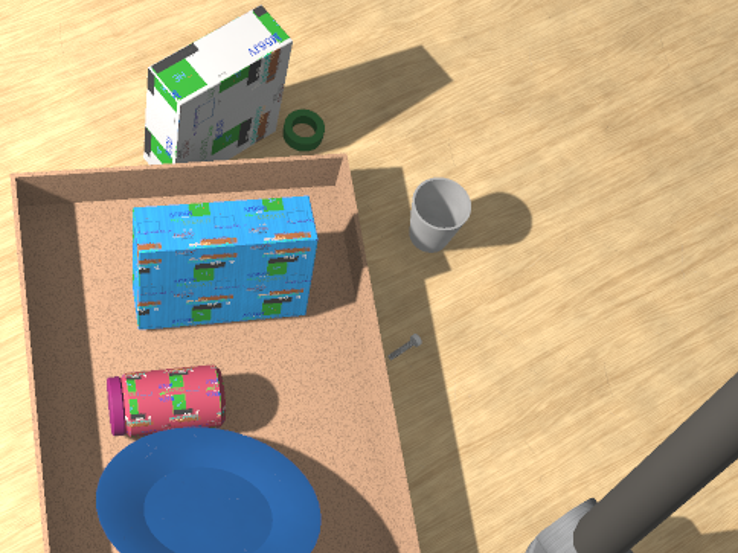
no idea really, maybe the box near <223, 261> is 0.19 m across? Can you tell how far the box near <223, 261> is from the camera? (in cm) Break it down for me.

True size: about 20.4 cm
Endpoints: (133, 269), (314, 256)
Size in the image = sqrt((314 - 133)^2 + (269 - 256)^2) = 181 px
Focal length: about 1540 px
Depth = focal length * true size / size in the image = 1540 * 20.4 / 181 = 173.6 cm
